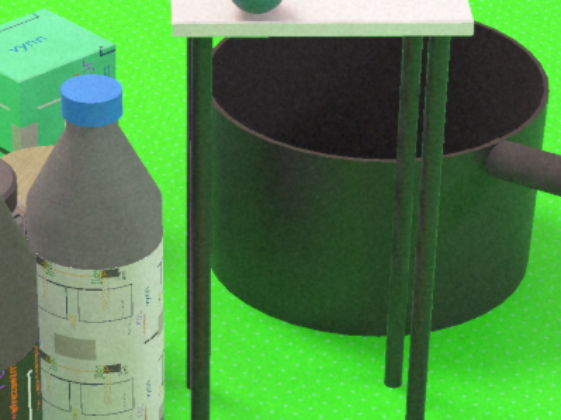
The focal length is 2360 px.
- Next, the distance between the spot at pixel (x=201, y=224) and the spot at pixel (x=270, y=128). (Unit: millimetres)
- As the crow flies, the spot at pixel (x=201, y=224) to the spot at pixel (x=270, y=128) is 346 millimeters.
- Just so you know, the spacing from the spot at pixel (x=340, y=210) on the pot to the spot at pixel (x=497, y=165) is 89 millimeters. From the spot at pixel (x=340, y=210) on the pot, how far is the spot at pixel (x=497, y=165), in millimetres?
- The straight-line distance between the spot at pixel (x=340, y=210) on the pot and the spot at pixel (x=497, y=165) is 89 millimeters.
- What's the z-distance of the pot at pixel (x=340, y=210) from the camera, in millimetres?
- The depth at the pot at pixel (x=340, y=210) is 1298 millimeters.
